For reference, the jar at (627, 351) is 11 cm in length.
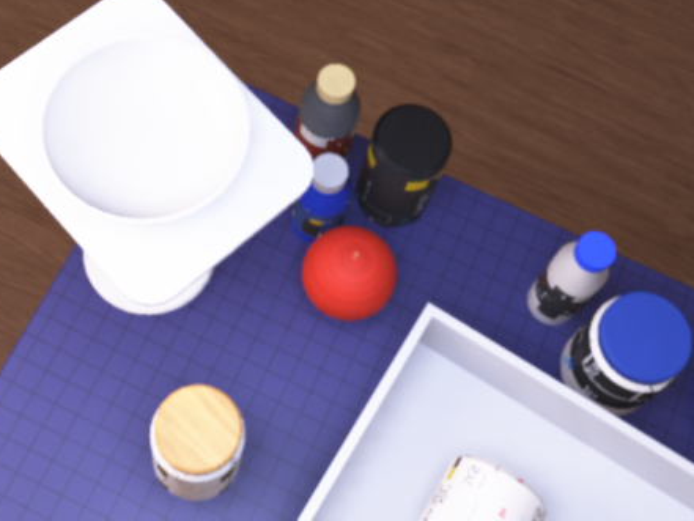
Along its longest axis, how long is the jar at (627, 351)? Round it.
11 cm

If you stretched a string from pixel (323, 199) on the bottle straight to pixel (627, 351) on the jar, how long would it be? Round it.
approx. 27 cm

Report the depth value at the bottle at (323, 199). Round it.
approx. 103 cm

